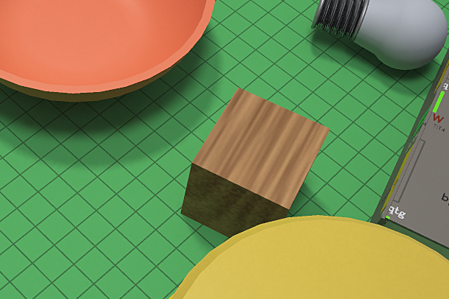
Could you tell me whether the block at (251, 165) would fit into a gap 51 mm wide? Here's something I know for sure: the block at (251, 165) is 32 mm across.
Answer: yep
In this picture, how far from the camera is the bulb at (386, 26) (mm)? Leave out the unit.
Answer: 261
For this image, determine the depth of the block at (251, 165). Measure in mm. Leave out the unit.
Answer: 216
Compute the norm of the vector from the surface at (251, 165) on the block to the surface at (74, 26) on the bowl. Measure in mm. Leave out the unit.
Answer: 103
